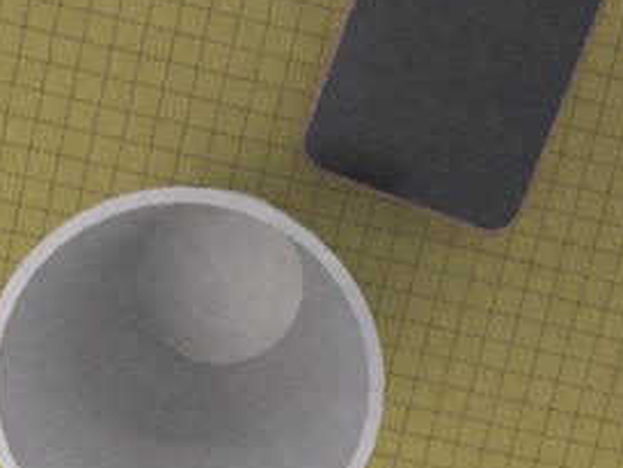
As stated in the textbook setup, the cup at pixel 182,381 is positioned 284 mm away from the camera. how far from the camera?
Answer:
284 mm
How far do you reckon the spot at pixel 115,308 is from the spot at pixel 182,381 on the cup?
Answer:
Approx. 30 mm
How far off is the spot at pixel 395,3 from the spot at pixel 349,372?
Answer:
Approx. 119 mm
